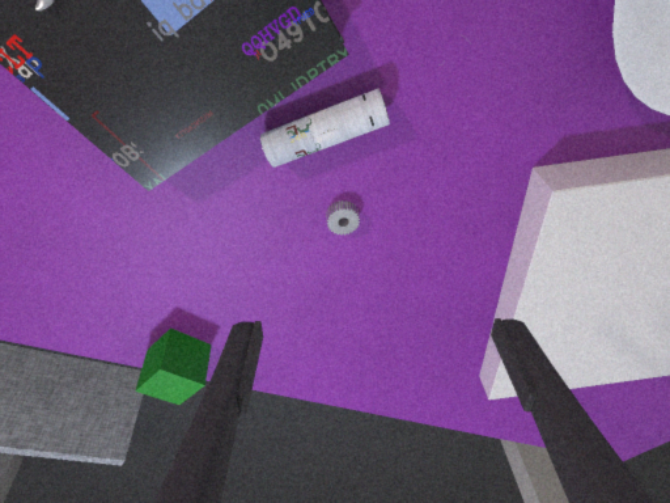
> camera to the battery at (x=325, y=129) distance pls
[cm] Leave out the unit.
20.4
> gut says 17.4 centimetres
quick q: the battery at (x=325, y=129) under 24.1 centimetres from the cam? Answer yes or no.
Yes.
